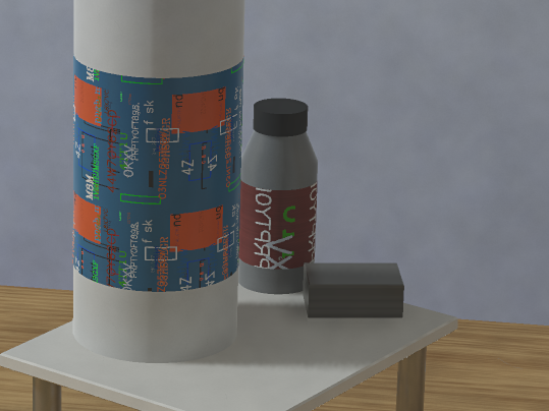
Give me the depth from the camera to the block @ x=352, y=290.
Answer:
About 1.46 meters from the camera.
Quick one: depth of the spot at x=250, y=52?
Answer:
Close to 2.08 meters.
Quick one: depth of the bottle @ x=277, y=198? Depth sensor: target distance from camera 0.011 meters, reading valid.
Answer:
0.011 meters can't be right. It looks like about 1.48 meters.
